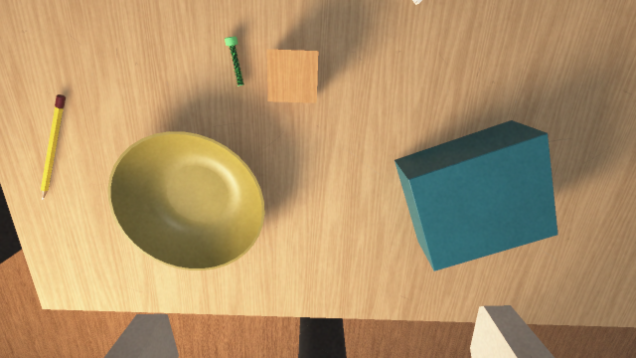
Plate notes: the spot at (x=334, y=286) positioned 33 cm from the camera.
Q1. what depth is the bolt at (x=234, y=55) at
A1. 24.3 cm

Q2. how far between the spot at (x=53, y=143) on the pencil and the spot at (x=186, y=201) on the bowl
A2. 11.3 cm

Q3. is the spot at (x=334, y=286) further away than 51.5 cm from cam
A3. No

